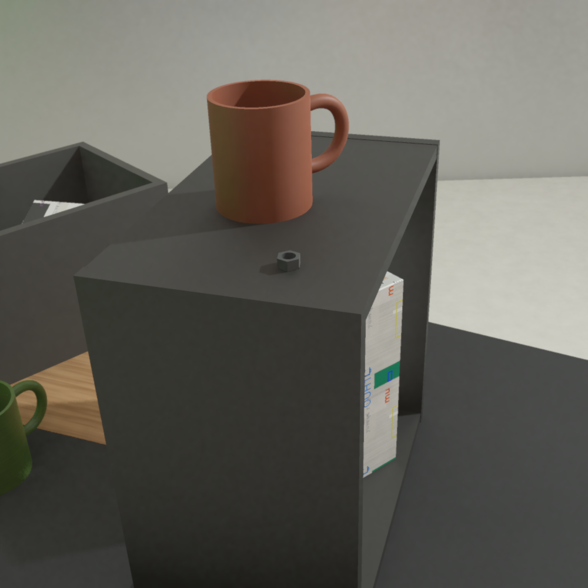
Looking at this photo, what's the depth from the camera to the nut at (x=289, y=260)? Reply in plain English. The range from the camera to the nut at (x=289, y=260) is 45.9 cm.
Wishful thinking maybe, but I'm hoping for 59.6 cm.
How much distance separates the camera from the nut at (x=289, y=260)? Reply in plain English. The nut at (x=289, y=260) is at a depth of 45.9 cm.
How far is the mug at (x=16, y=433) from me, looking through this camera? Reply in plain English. The distance between the lens and the mug at (x=16, y=433) is 70.8 cm.
